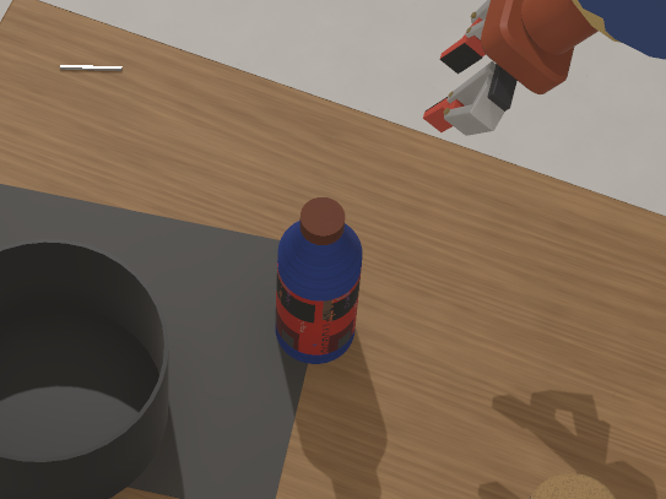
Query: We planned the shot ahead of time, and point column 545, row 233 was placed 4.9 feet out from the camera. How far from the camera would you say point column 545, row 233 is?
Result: 4.9 feet
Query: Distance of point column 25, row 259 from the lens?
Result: 4.6 feet
